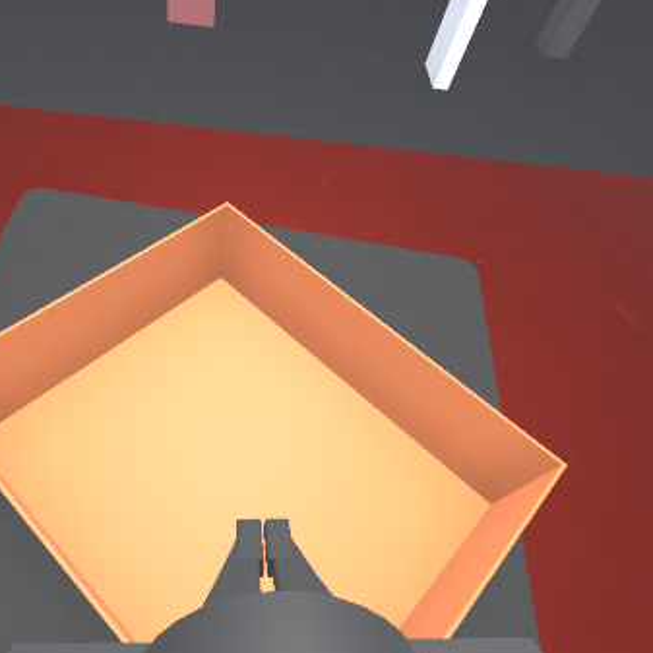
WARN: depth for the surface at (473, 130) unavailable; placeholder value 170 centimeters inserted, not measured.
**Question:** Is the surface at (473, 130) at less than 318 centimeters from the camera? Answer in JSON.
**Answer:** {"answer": true}

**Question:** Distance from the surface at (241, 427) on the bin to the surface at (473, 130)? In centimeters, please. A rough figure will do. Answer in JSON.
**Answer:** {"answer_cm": 202}

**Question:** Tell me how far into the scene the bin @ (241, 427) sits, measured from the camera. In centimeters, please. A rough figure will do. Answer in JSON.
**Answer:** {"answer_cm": 32}

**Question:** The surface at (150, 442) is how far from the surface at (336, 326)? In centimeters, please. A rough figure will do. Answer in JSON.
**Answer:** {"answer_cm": 15}

